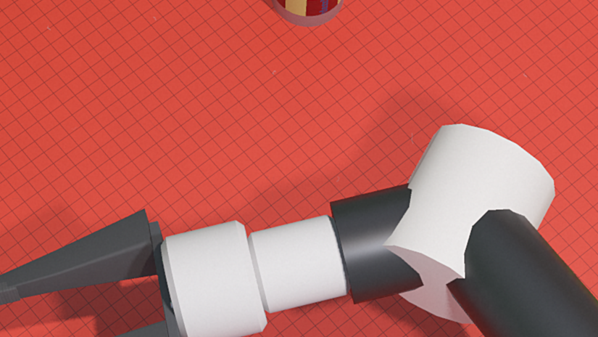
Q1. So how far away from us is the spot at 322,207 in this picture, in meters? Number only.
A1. 1.359

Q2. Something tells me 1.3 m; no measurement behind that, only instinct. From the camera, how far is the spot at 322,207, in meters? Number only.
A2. 1.359

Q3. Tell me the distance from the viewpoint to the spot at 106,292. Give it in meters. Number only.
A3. 1.331

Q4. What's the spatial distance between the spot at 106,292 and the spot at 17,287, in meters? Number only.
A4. 0.127

